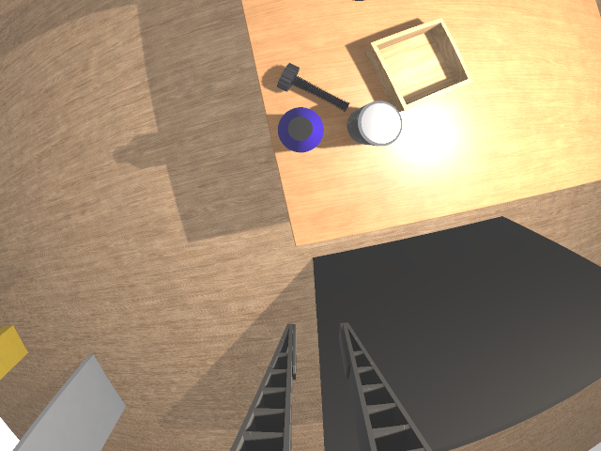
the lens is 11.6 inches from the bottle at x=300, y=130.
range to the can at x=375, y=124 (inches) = 13.2
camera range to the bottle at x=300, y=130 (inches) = 11.6
